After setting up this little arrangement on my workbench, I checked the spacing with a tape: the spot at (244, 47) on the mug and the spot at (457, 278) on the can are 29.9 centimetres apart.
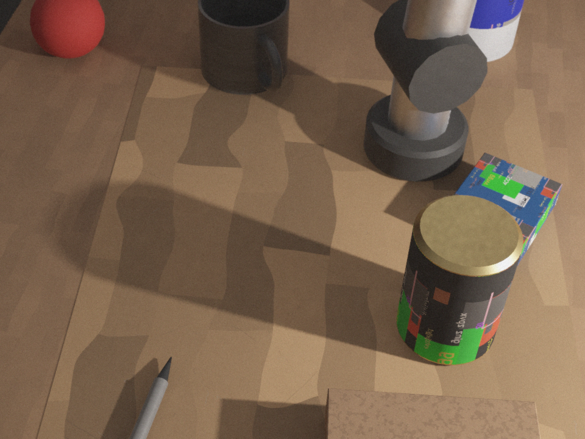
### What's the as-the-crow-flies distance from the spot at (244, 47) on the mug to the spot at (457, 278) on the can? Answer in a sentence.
The distance from the spot at (244, 47) on the mug to the spot at (457, 278) on the can is 29.9 centimetres.

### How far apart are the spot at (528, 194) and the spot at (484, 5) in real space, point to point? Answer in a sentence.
The segment joining the spot at (528, 194) and the spot at (484, 5) has a length of 18.6 centimetres.

